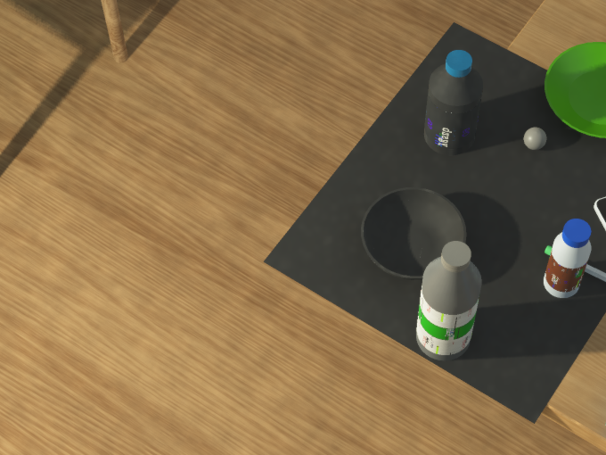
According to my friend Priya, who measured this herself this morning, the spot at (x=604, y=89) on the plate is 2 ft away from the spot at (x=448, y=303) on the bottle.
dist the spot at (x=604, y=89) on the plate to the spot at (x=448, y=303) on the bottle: 2 ft
